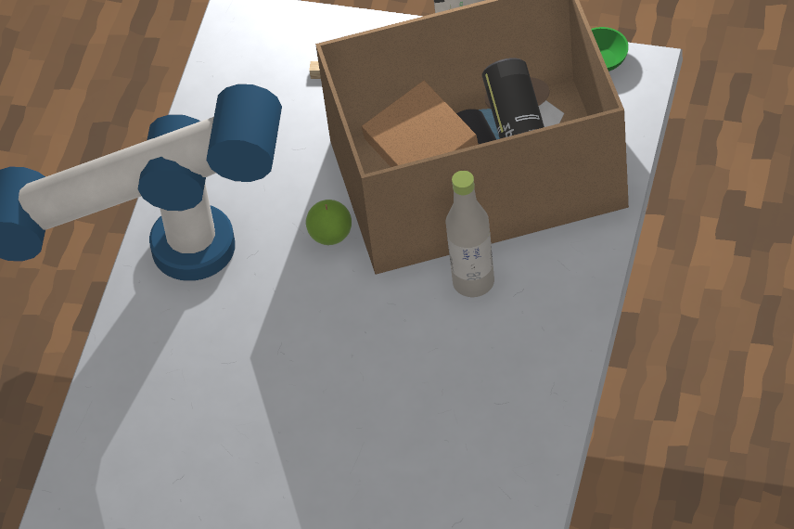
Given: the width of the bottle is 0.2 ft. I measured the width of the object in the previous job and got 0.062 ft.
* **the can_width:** 0.2 ft.
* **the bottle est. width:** 0.2 ft.
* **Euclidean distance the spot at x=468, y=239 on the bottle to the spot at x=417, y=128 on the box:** 0.7 ft.
